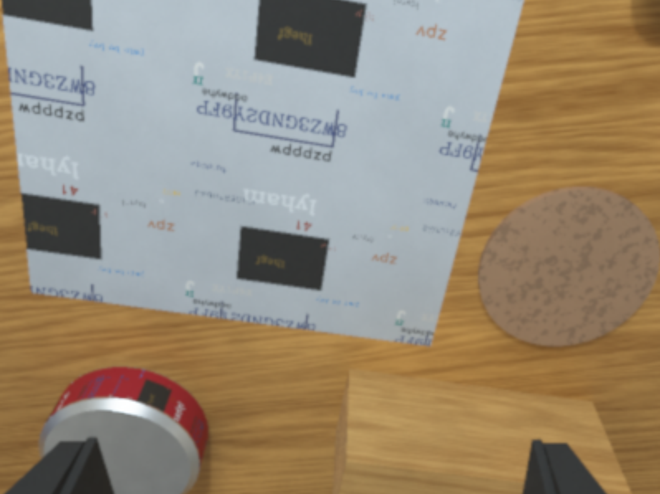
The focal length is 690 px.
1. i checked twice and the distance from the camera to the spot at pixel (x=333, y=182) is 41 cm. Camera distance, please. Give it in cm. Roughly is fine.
41 cm
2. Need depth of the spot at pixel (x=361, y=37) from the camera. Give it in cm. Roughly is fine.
37 cm
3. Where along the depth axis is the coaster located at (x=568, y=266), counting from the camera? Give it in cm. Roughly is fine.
42 cm
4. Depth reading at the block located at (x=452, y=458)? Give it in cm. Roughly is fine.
41 cm
